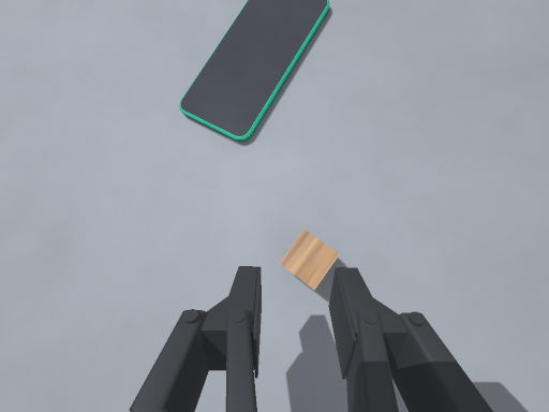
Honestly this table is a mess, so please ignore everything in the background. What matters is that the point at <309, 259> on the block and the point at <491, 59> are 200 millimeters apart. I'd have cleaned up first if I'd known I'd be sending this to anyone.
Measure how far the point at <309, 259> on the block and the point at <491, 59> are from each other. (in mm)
200 millimeters
